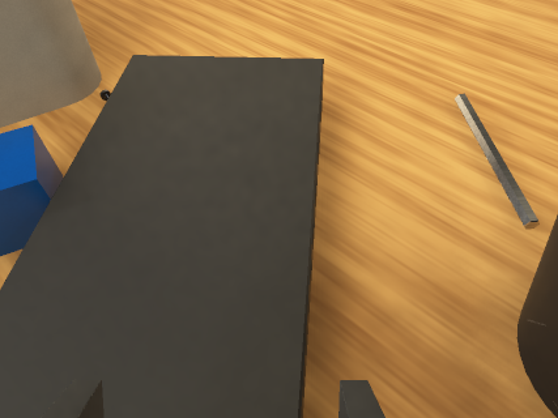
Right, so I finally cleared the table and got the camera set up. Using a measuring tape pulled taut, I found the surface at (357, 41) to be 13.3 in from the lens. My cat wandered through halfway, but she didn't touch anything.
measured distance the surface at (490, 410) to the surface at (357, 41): 10.3 in
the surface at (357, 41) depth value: 13.3 in
